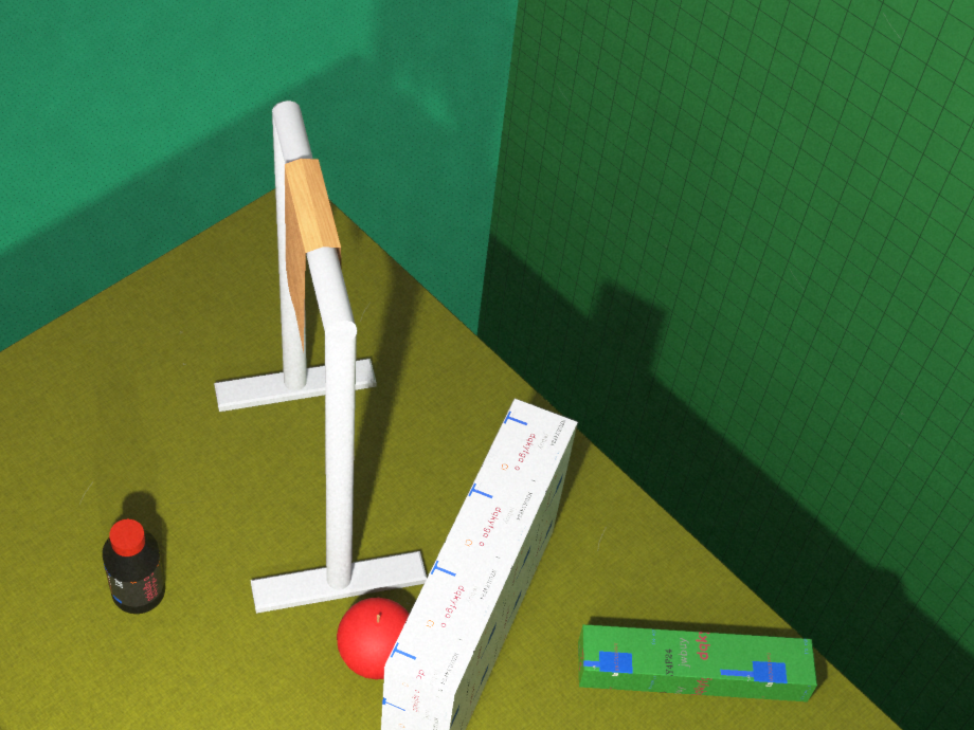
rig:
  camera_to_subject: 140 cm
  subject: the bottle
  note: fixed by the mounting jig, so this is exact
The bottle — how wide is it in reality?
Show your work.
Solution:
Depth = 140.0 cm (given)
Edge pixels: (106, 571), (160, 561)
Size in the image = sqrt((160 - 106)^2 + (571 - 561)^2) = 55 px
Focal length ≈ 1580 px
Physical size = depth * size in the image / focal length = 140.0 * 55 / 1580 = 4.9 cm
